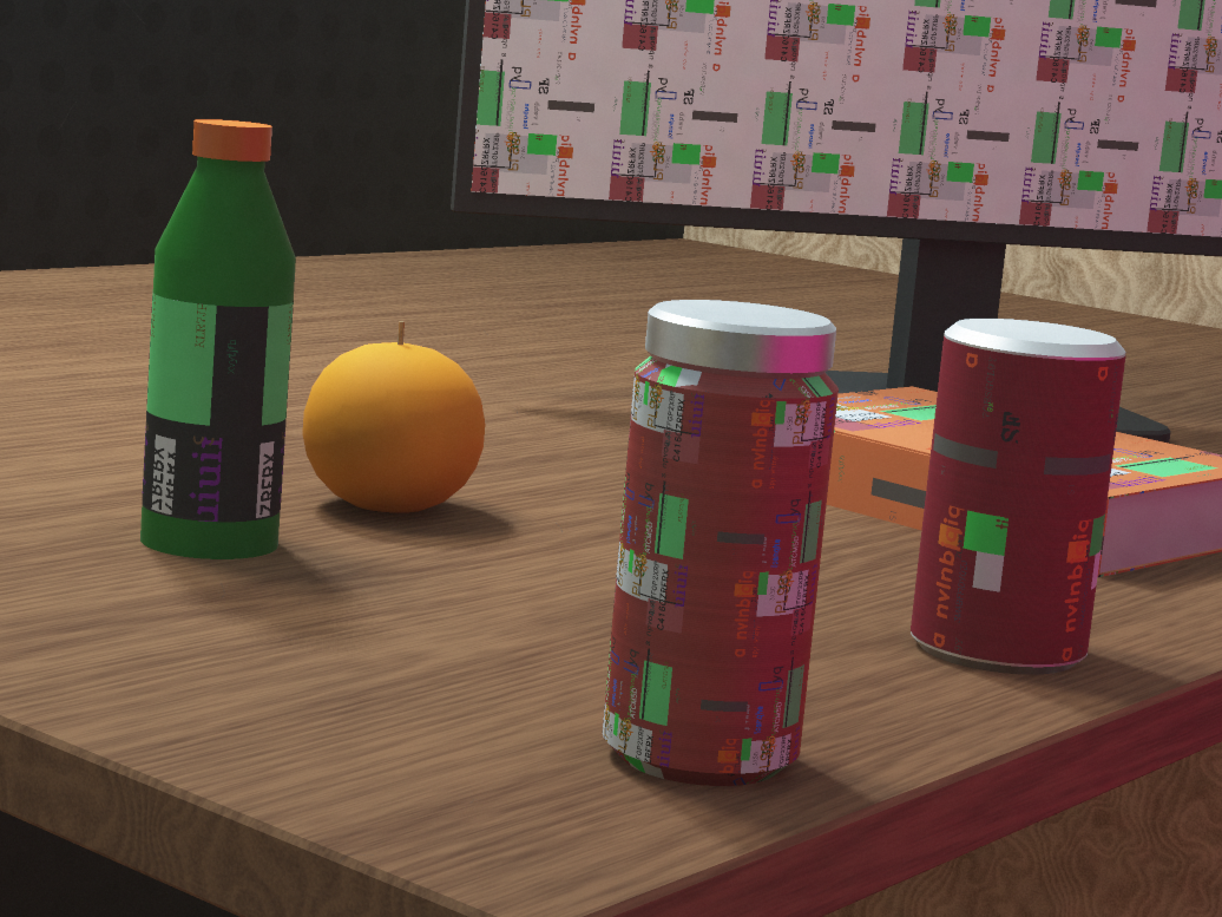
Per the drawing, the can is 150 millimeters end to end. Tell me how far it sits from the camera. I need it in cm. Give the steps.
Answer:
Physical size ~ 15.0 cm, as given
Edges: (994, 670), (1037, 322)
Apparent size = sqrt((1037 - 994)**2 + (670 - 322)**2) = 351 px
Focal length ~ 2430 px
Depth = focal length * physical size / apparent size = 2430 * 15.0 / 351 = 103.8 cm
